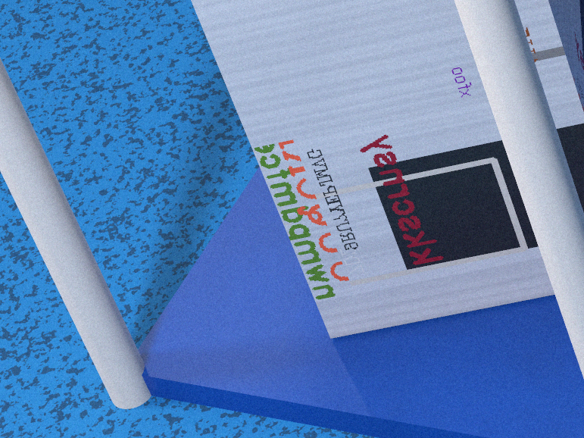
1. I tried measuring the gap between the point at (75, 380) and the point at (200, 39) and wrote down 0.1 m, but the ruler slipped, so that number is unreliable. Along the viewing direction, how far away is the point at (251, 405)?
0.833 m
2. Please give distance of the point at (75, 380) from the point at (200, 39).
0.14 m
